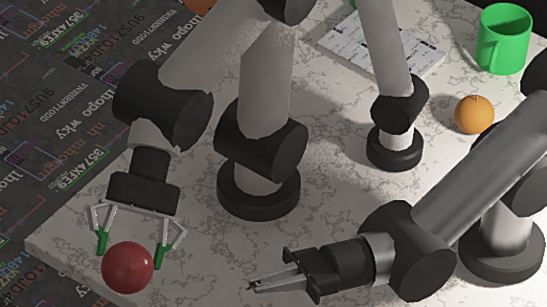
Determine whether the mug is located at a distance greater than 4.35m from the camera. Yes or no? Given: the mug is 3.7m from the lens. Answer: no
